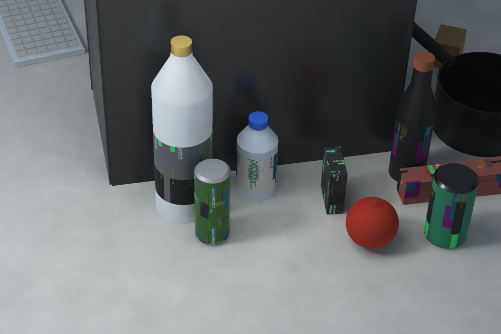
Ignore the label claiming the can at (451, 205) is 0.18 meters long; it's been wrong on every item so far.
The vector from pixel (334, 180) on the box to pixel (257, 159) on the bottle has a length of 0.12 meters.
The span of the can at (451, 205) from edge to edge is 0.06 meters.
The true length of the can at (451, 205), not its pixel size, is 0.13 meters.
